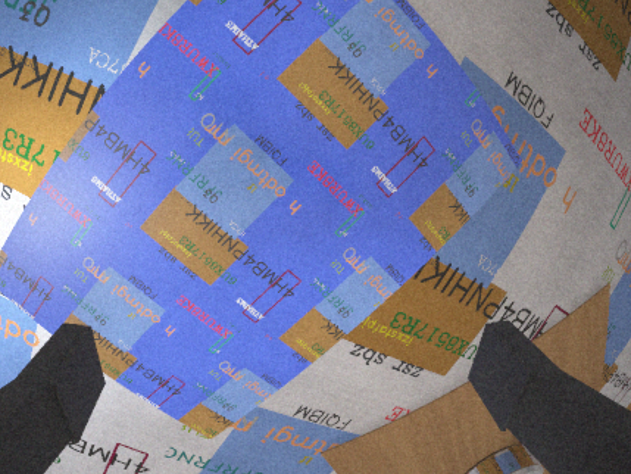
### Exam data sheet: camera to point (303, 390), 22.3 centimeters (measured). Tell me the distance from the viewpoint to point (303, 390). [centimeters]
22.3 centimeters

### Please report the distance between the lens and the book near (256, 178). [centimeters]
16.3 centimeters

